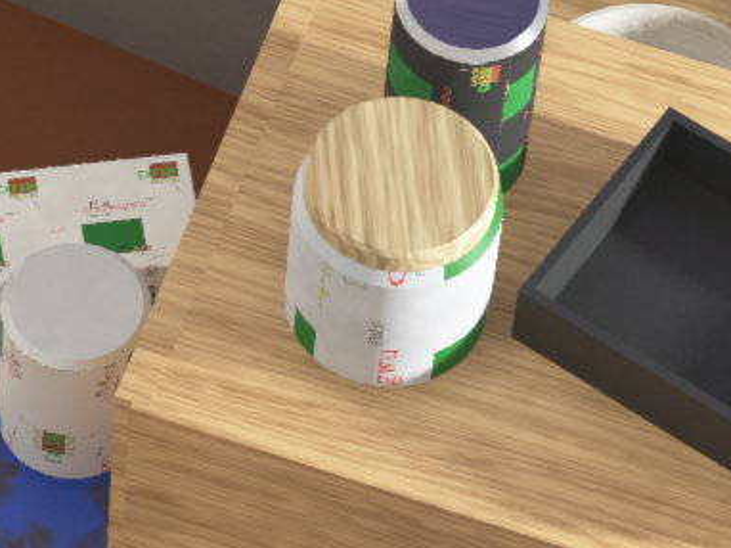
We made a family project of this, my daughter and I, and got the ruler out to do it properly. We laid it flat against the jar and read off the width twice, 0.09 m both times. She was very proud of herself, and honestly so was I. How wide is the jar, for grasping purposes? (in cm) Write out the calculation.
True span ≈ 9.0 cm (given)
No estimate is needed, so the answer is 9.0 cm.
